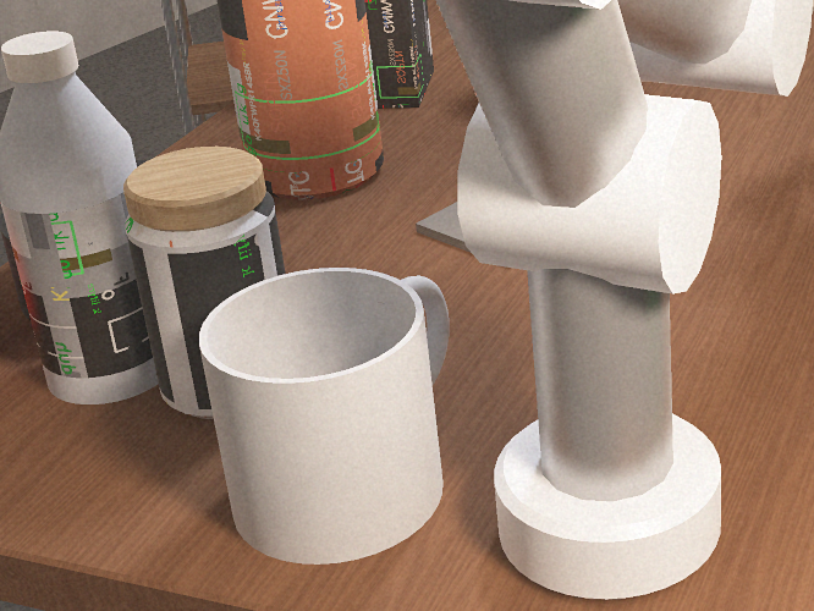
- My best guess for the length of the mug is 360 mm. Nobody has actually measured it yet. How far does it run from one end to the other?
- The true length of the mug, not its pixel size, is 122 mm.
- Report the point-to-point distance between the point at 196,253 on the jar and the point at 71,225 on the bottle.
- In the real scene, the point at 196,253 on the jar and the point at 71,225 on the bottle are separated by 65 mm, point to point.
